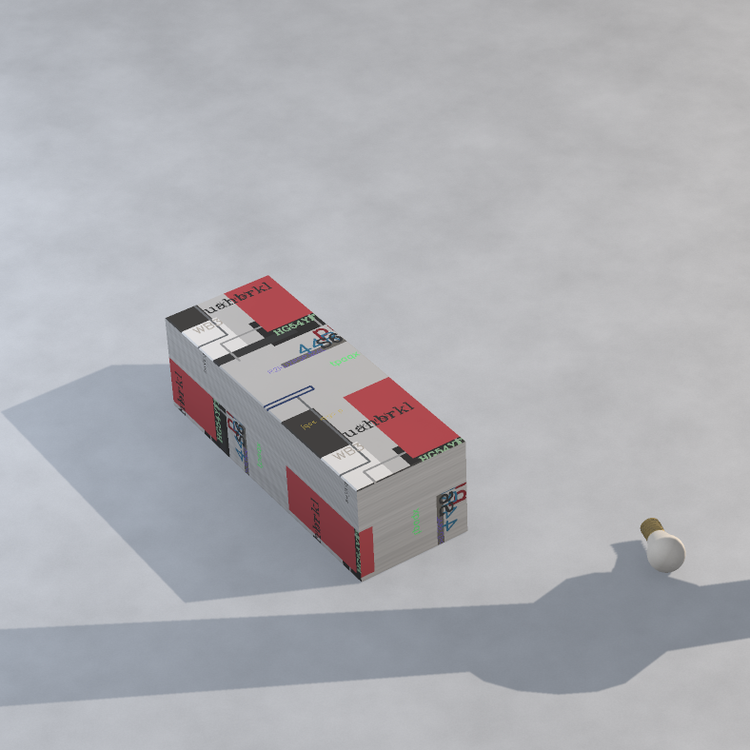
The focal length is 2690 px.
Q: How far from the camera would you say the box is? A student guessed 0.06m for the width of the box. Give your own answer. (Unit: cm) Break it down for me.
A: True span: about 9.7 cm
Edge pixels: (259, 484), (373, 363)
Apparent span = sqrt((373 - 259)^2 + (484 - 363)^2) = 166 px
Distance from the camera = focal length * true span / apparent span = 2690 * 9.7 / 166 = 157.2 cm
